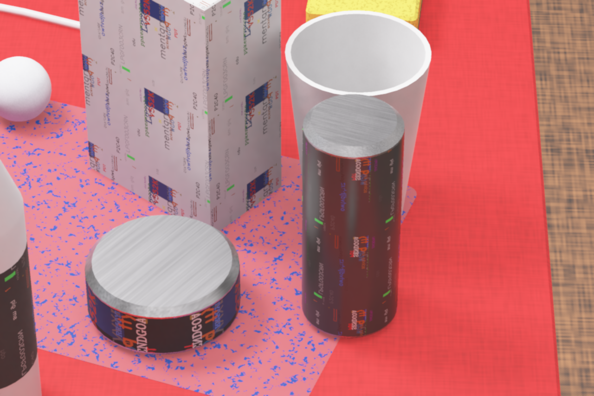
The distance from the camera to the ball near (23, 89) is 136.7 cm.
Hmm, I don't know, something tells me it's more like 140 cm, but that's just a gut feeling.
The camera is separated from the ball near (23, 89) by 136.7 cm.
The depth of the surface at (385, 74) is 130.5 cm.
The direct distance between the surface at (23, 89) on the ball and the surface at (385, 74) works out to 22.5 cm.
